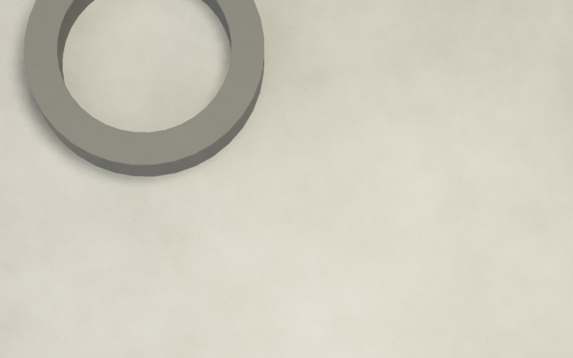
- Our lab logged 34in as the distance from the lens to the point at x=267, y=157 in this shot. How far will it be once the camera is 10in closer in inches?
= 24
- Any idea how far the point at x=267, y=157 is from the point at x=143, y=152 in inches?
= 2.5
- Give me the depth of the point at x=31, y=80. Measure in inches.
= 33.2
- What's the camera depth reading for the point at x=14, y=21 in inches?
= 34.5
